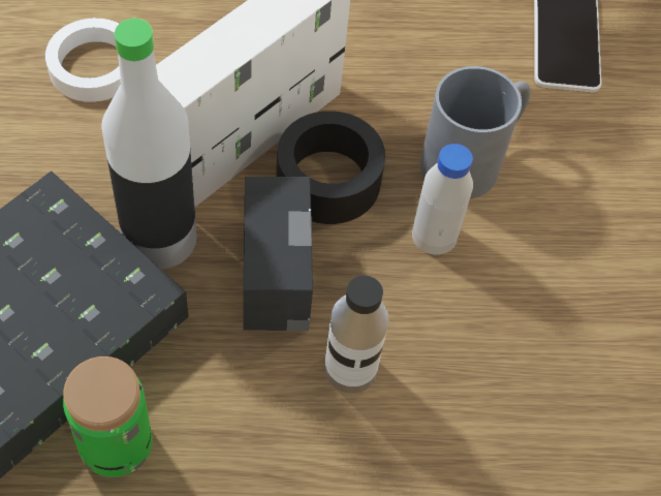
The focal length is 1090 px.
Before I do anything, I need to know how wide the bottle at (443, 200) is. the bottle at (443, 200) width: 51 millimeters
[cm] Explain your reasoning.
Actual size ≈ 5.1 cm (as stated)
So the width is 5.1 cm.
